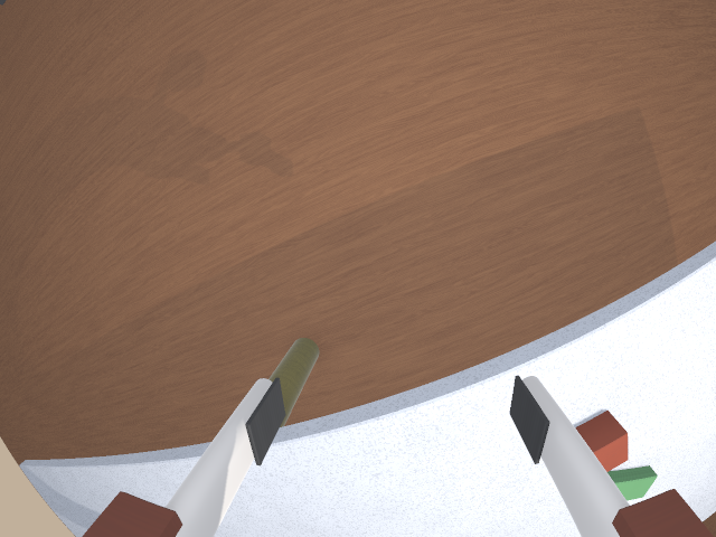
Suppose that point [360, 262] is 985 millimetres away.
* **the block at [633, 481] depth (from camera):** 225 millimetres
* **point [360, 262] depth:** 985 millimetres
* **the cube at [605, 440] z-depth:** 206 millimetres
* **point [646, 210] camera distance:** 836 millimetres
